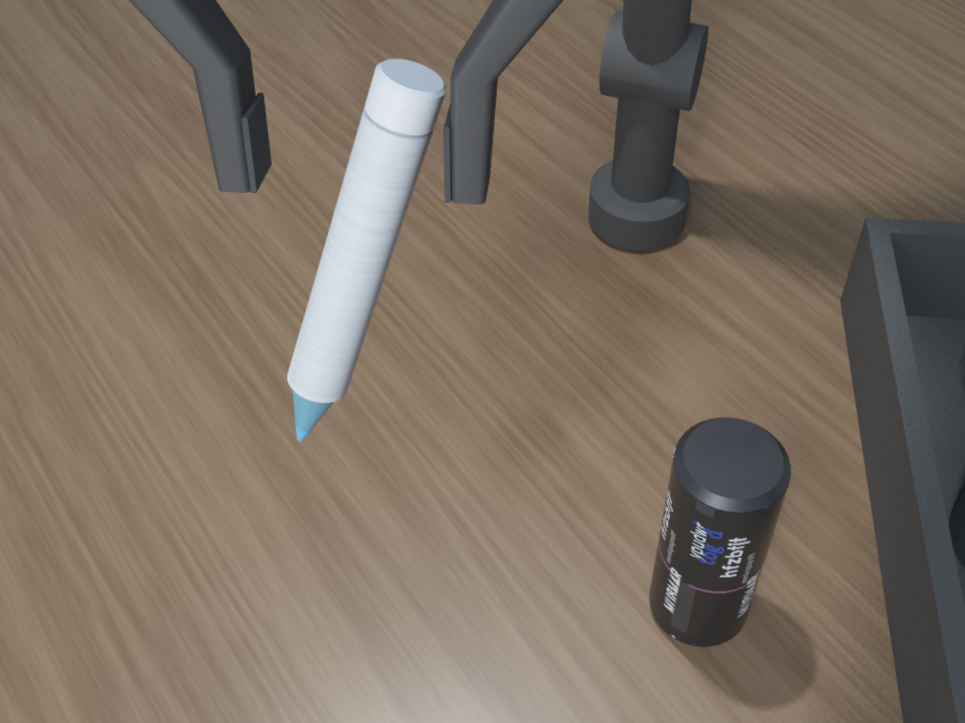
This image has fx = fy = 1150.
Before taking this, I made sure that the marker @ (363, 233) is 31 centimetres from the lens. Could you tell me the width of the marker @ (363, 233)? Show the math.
Distance ≈ 31.0 cm (as stated)
Opposite edges: (326, 241), (389, 261)
Span in pixels = √((389 - 326)² + (261 - 241)²) = 66 px
Physical span = distance · span in pixels / focal length = 31.0 · 66 / 1150 = 1.8 cm
